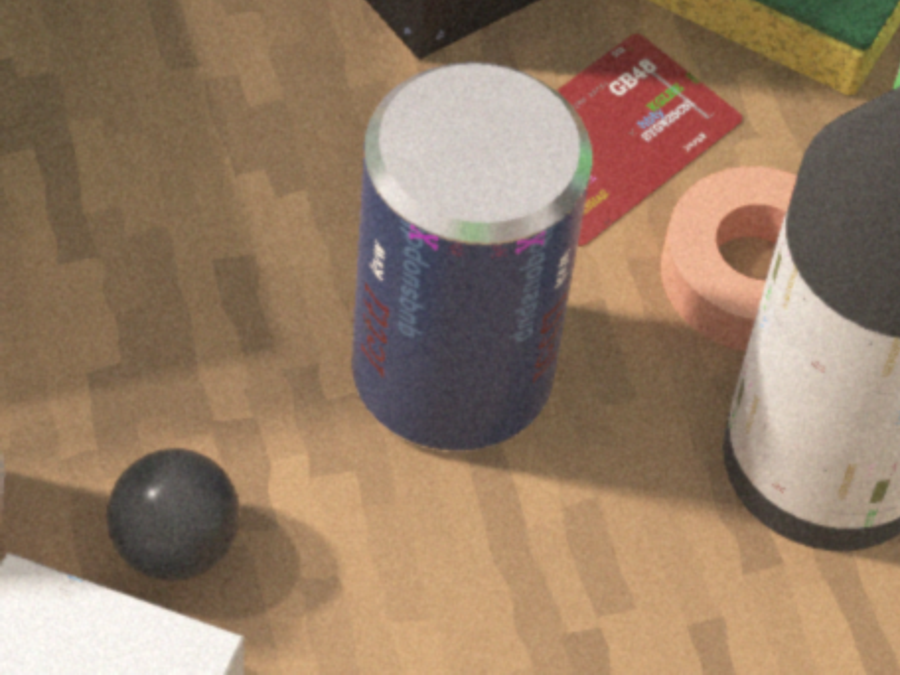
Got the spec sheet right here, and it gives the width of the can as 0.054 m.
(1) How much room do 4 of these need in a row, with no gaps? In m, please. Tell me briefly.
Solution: It works out to 0.216 m.
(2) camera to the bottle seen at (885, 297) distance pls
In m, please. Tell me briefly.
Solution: The depth is 0.59 m.
